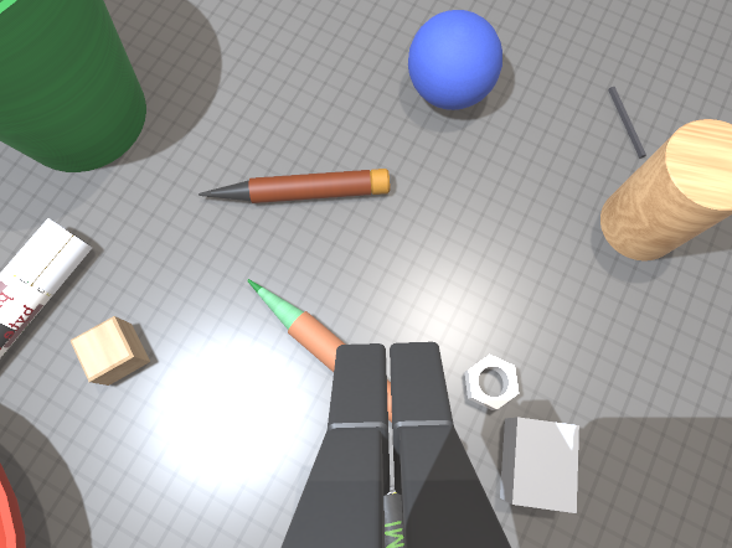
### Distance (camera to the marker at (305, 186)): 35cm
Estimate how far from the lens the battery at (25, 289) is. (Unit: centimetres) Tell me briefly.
That's 32.3cm.

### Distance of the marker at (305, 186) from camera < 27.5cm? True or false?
false

